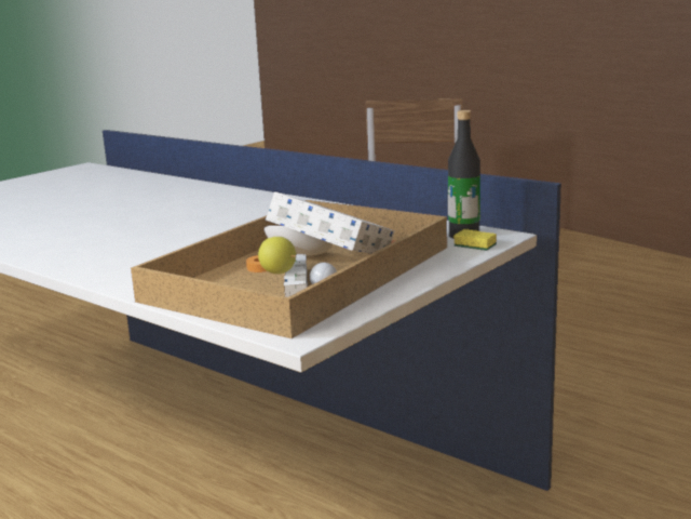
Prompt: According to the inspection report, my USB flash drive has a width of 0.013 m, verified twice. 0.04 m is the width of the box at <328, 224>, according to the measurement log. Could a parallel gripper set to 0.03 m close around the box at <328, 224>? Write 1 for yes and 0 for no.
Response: 0

